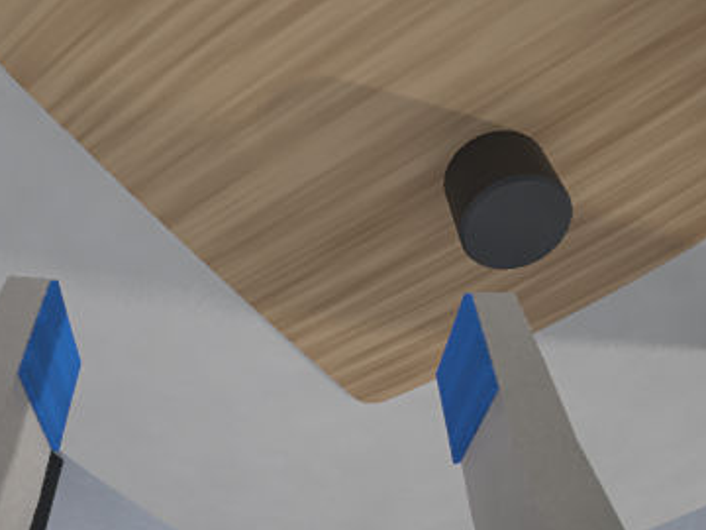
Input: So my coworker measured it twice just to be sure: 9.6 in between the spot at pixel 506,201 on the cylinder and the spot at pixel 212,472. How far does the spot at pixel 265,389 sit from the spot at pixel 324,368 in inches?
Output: Straight line: 1.3 in.
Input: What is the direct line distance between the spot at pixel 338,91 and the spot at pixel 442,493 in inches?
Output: 11 in
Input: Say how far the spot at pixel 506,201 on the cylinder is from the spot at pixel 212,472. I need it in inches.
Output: 9.6 in, as you mentioned.
